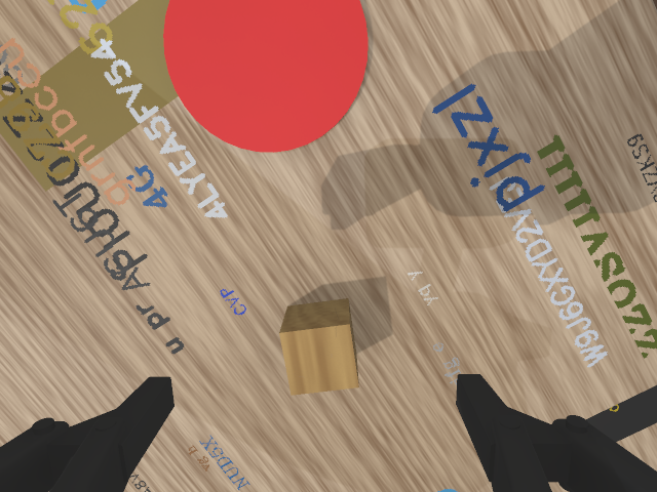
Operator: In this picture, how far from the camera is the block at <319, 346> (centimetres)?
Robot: 19.1 centimeters
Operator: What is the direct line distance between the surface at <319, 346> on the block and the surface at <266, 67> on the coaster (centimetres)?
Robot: 12.3 centimeters
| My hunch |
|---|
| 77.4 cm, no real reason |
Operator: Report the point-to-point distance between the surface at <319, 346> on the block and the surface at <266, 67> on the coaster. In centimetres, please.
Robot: 12.3 centimeters
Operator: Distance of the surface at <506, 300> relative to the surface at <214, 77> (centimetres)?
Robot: 17.2 centimeters
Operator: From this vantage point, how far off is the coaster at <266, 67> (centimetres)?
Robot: 18.8 centimeters
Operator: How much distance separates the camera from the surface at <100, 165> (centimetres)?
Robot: 20.5 centimeters
